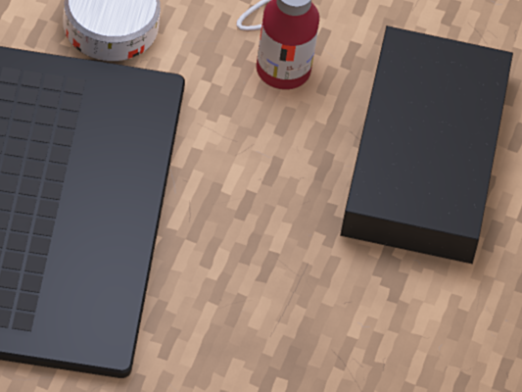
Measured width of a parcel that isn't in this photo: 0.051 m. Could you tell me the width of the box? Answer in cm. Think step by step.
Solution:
Distance ~ 242.8 cm
Edges: (362, 130), (493, 158)
Size in the image = sqrt((493 - 362)**2 + (158 - 130)**2) = 134 px
Focal length ~ 2810 px
True size = distance * size in the image / focal length = 242.8 * 134 / 2810 = 11.6 cm
